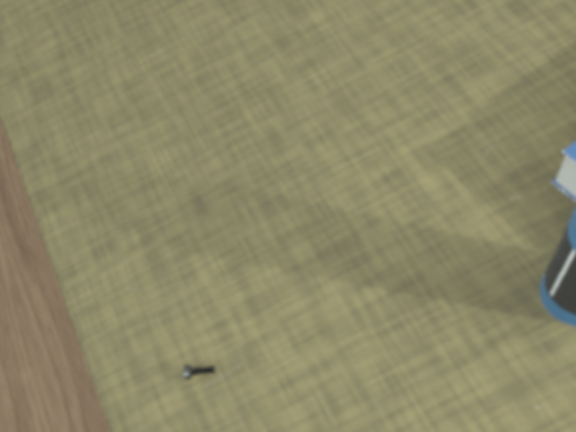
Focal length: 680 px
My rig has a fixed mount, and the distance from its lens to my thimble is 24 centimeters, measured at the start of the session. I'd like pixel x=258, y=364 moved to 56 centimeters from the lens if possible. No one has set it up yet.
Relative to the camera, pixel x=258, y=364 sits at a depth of 41.9 centimeters.
